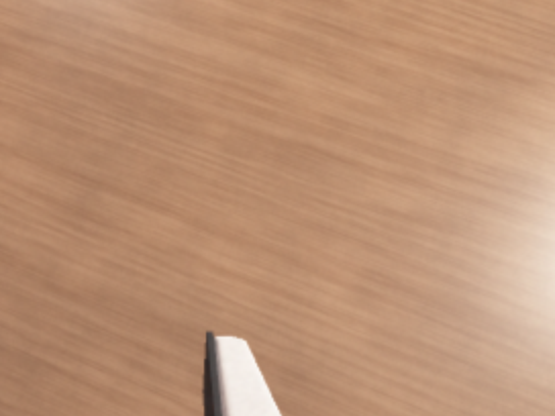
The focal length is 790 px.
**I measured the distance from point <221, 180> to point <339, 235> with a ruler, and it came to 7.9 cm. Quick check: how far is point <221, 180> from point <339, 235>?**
Straight line: 7.9 cm.

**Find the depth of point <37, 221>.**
That's 46.6 cm.

